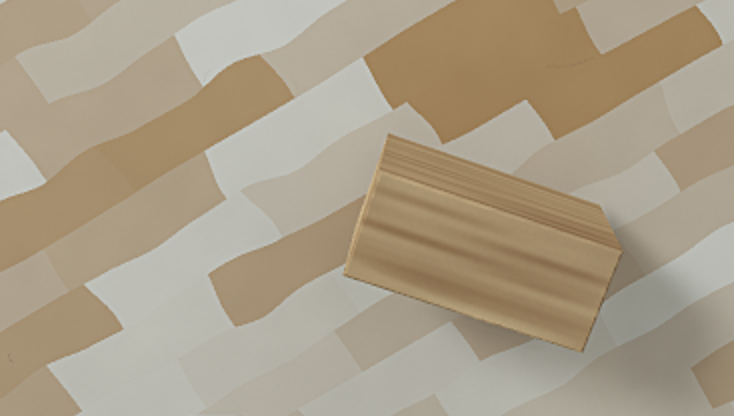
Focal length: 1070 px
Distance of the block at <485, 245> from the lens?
0.187 meters.
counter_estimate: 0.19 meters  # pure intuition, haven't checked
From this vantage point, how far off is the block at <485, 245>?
0.187 meters, roughly.
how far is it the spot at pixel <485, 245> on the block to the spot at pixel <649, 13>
Roughly 0.058 meters.
